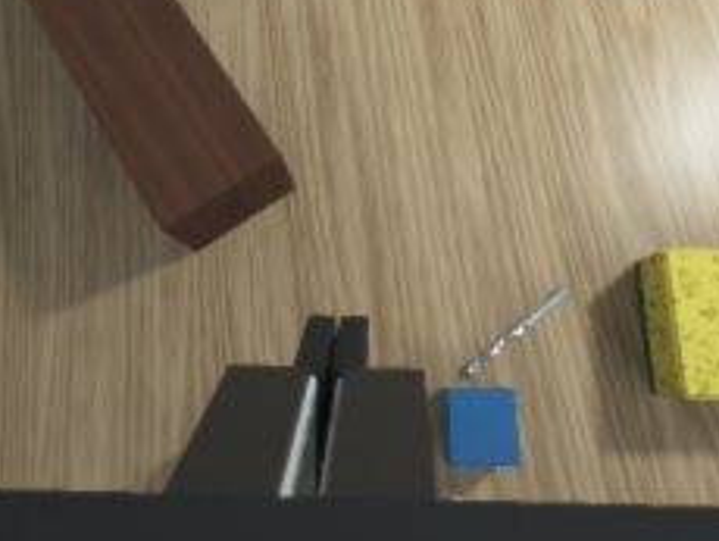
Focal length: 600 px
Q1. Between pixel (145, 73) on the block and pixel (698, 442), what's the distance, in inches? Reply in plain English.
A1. Looks like 11.2 inches.

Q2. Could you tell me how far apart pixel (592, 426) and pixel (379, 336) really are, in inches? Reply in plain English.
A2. roughly 3.9 inches

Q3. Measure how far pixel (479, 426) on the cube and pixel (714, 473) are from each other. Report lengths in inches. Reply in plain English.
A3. 4.3 inches or so.

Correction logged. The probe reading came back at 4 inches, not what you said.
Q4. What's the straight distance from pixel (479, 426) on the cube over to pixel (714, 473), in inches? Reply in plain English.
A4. That's given as 4 inches.

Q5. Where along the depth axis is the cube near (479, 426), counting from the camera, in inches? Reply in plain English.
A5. 9.2 inches from the camera.

